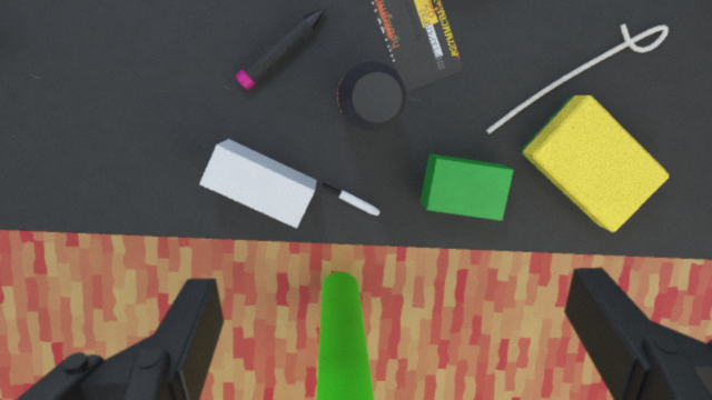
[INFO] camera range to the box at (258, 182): 0.392 m.
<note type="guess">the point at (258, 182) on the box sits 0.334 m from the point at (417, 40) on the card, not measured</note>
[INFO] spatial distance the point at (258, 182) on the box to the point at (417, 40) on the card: 0.179 m.
